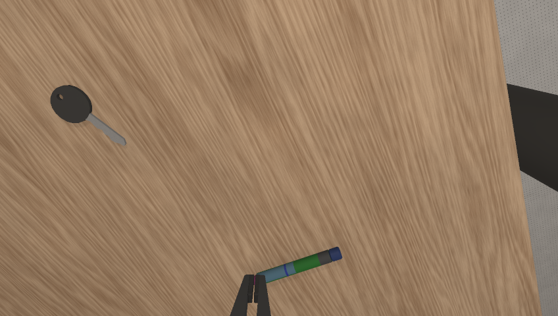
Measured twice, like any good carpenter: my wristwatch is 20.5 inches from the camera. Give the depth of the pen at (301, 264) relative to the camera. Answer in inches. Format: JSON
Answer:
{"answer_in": 9.6}
